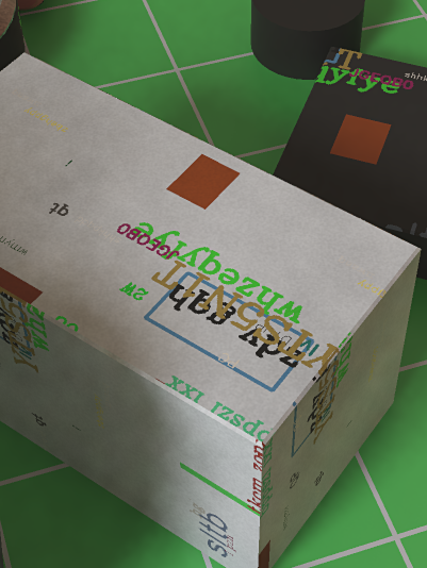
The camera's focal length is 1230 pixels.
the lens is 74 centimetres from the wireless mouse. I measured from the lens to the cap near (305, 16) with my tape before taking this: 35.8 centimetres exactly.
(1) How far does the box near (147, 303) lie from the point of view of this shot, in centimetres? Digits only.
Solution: 24.1
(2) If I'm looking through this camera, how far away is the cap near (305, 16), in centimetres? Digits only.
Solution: 35.8
